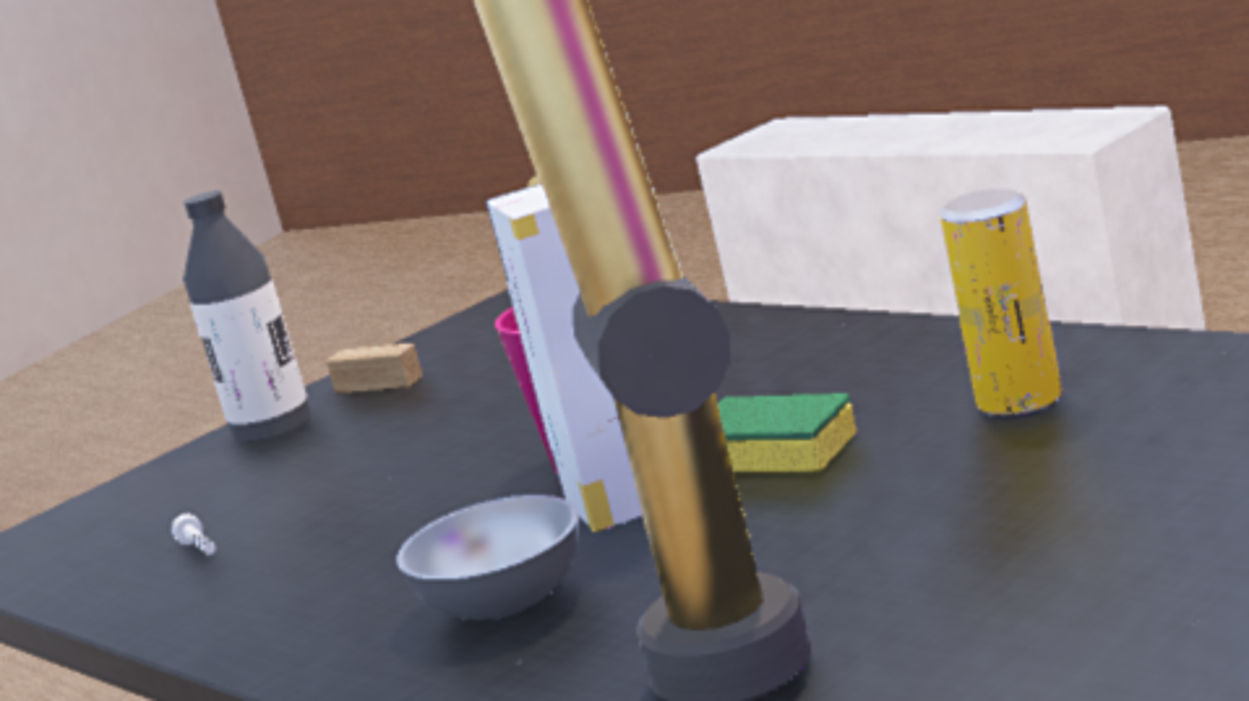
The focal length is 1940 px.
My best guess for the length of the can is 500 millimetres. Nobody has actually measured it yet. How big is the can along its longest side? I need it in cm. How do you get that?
Depth ≈ 117.3 cm
Edges: (979, 190), (1024, 415)
Size in pixels = √((1024 − 979)² + (415 − 190)²) = 229 px
Actual size = depth × size in pixels ÷ focal length = 117.3 × 229 ÷ 1940 = 13.8 cm
